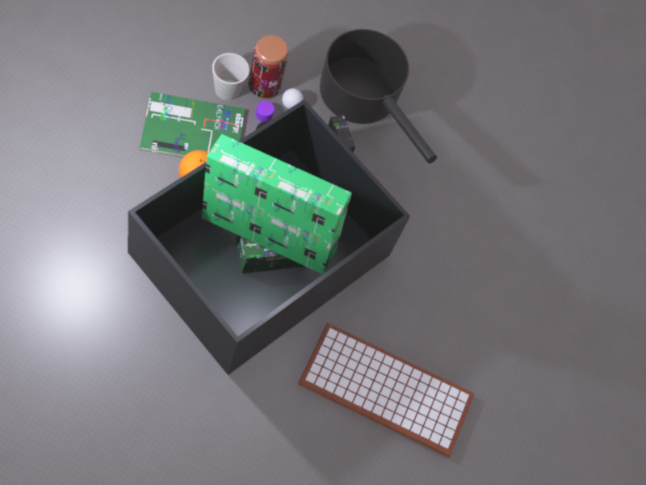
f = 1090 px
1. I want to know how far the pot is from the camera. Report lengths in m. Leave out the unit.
2.27
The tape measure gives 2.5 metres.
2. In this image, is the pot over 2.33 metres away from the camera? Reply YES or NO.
YES.
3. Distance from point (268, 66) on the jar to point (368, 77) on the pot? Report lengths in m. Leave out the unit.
0.29
